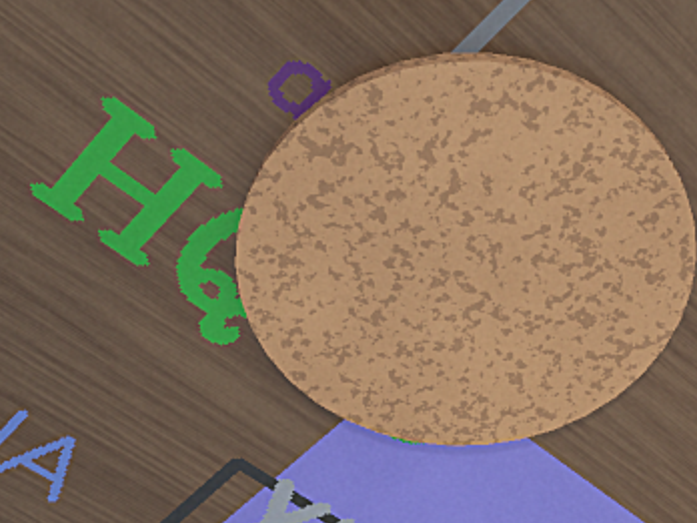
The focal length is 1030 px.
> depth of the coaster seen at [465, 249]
approximately 20.5 centimetres
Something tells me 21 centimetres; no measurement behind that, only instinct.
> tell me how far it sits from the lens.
approximately 20.5 centimetres
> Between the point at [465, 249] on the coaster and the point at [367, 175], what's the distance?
approximately 2.5 centimetres
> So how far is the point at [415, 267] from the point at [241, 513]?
approximately 8.6 centimetres
